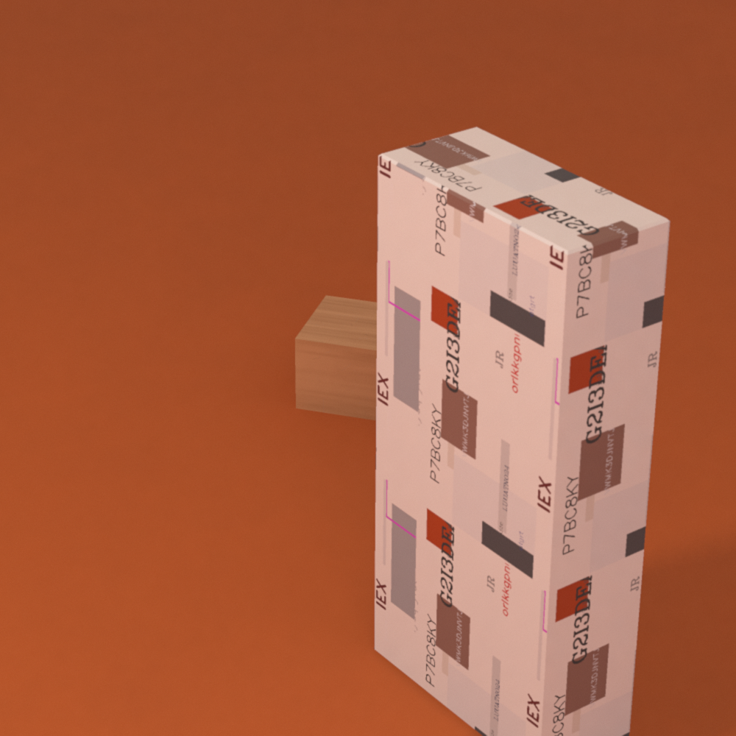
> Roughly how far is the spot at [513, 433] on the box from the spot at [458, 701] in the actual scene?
114 mm.
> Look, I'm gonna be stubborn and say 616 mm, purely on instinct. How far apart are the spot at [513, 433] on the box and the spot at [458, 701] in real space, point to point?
114 mm.
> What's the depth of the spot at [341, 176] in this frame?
1103 mm.
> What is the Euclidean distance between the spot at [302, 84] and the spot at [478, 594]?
603 mm.
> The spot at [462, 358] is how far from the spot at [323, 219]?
423 mm.
